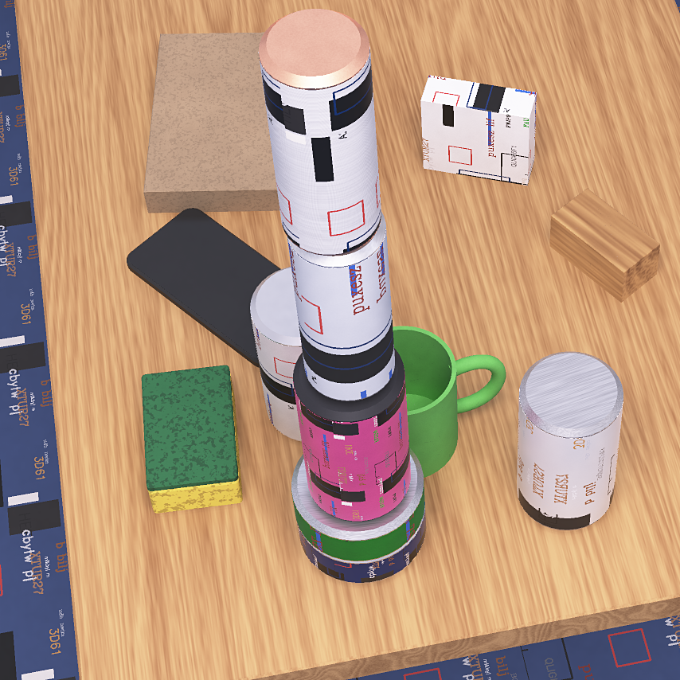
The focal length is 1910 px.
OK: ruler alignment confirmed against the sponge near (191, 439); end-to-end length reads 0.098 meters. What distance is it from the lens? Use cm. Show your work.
Real size ≈ 9.8 cm (given)
Edge pixels: (184, 369), (195, 508)
Size in pixels = √((195 - 184)² + (508 - 369)²) = 139 px
Distance = focal length × real size / size in pixels = 1910 × 9.8 / 139 = 134.7 cm
